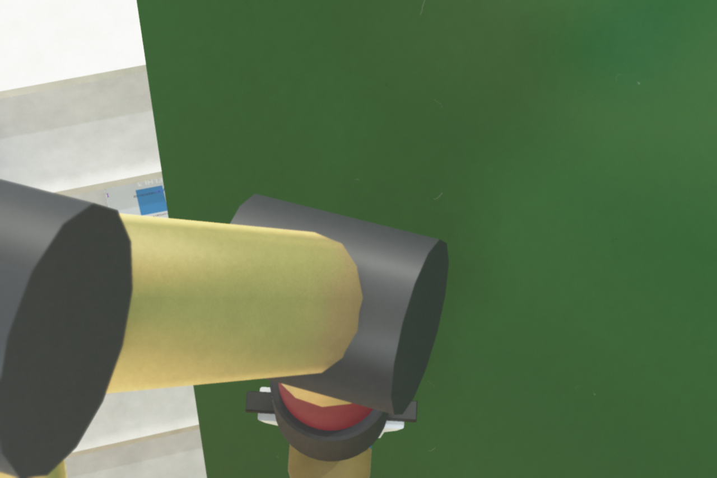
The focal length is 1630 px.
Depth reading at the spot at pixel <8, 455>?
about 42.8 centimetres
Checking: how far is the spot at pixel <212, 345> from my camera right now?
about 55.6 centimetres
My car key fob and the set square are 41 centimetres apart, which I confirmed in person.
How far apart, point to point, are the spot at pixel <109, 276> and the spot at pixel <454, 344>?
about 73.4 centimetres
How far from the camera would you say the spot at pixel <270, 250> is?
about 60.8 centimetres
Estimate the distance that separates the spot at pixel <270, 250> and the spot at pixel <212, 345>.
about 6.3 centimetres
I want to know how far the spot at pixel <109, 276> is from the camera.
about 46.4 centimetres
